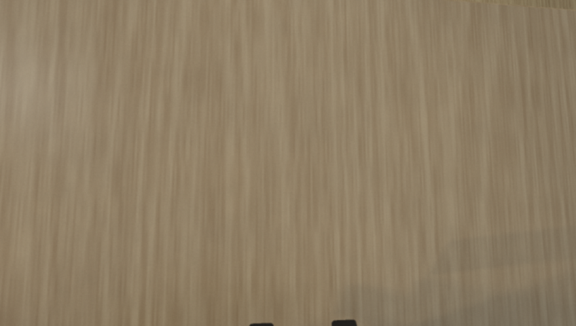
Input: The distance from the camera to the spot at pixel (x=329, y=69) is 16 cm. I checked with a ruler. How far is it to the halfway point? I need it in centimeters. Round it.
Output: 8
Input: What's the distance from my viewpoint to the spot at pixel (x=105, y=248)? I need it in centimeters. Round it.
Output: 14
